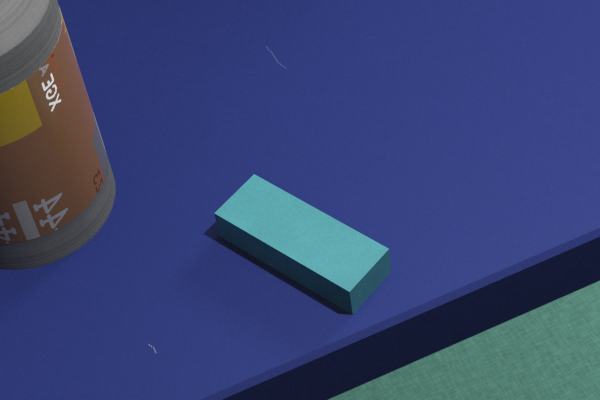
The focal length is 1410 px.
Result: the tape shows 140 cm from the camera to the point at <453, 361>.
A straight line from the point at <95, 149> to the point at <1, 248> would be 5 cm long.
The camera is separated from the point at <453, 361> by 140 cm.
